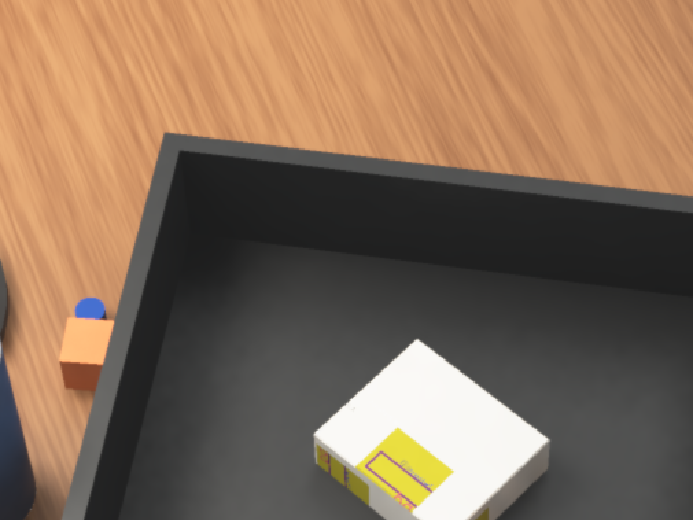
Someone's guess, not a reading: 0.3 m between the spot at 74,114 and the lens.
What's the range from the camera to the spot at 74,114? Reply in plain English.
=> The depth of the spot at 74,114 is 1.39 m.
